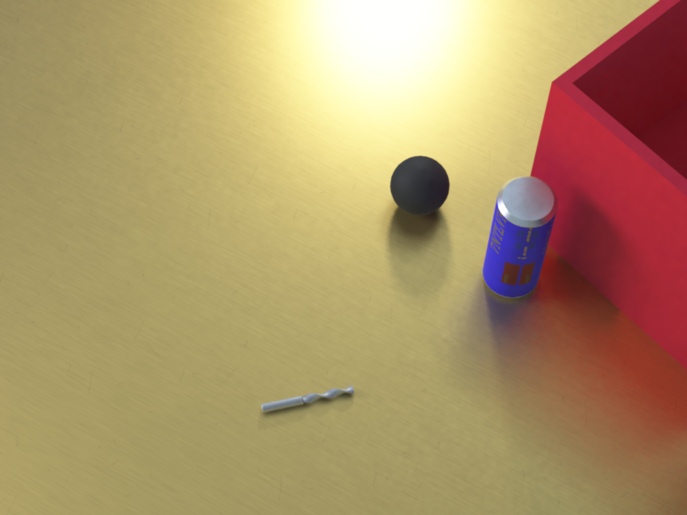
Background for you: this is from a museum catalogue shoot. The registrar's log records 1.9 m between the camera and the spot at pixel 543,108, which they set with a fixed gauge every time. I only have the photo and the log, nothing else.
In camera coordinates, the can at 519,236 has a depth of 1.65 m.
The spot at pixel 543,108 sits 1.9 m from the camera.
